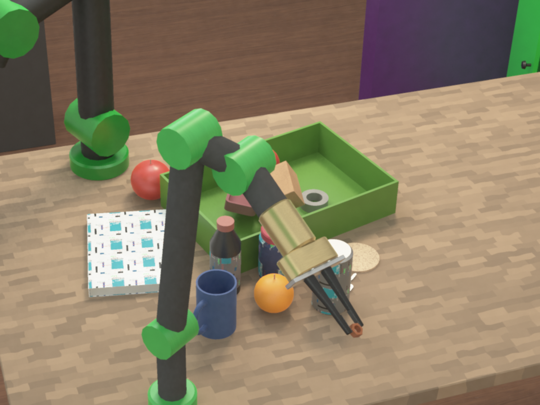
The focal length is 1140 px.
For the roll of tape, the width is 5 centimeters.
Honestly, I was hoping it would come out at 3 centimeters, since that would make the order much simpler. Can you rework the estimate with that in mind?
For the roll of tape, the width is 5 centimeters.
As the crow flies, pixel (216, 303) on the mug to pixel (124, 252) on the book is 28 centimeters.
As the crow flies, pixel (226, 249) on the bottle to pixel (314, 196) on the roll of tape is 35 centimeters.
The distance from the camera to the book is 208 centimeters.
